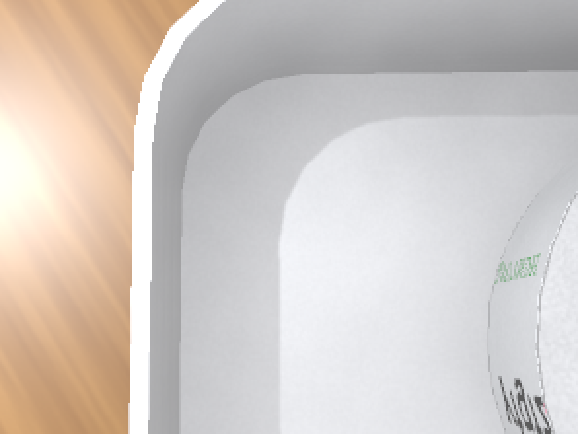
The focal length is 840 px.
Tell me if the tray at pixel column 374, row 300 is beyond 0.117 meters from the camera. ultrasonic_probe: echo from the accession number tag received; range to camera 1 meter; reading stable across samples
yes
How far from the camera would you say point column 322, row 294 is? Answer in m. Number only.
0.154
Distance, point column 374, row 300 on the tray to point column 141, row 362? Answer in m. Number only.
0.059
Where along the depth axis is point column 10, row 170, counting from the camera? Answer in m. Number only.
0.158
